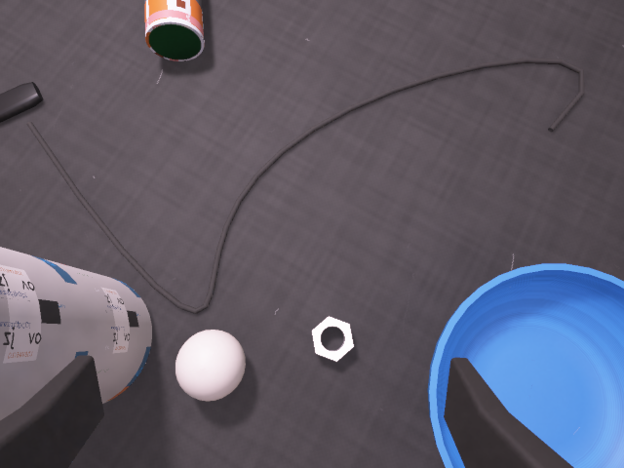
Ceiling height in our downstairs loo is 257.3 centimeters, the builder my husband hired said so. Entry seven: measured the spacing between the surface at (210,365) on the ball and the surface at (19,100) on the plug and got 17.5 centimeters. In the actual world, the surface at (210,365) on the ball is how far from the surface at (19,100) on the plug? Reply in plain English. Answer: The Euclidean distance from the surface at (210,365) on the ball to the surface at (19,100) on the plug measures 17.5 centimeters.
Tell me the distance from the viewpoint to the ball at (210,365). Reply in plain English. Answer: Measured from the camera, the ball at (210,365) is 15.8 centimeters away.
